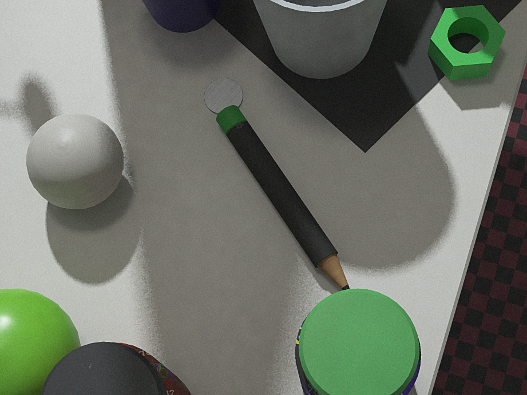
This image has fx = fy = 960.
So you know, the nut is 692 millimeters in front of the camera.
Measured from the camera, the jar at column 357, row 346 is 529 millimeters away.
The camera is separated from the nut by 692 millimeters.
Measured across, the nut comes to 46 millimeters.
